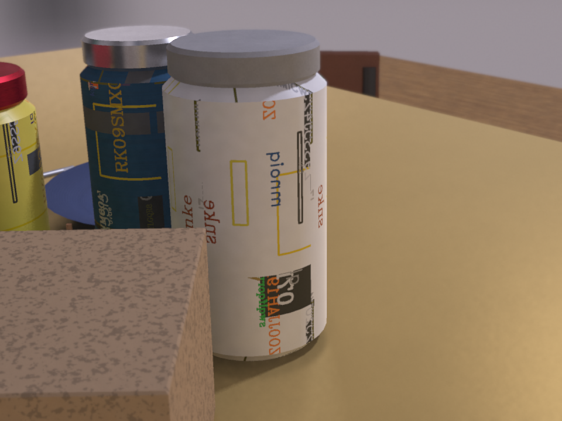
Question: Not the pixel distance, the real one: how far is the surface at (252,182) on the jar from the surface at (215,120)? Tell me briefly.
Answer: roughly 31 mm

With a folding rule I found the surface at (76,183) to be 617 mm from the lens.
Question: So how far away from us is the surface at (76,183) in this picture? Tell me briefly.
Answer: The depth is 617 mm.

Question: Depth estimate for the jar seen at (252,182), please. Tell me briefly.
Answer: 363 mm.

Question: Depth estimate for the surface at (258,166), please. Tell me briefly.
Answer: The camera is 361 mm from the surface at (258,166).

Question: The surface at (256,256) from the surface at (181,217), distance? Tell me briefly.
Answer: It comes to 39 mm.

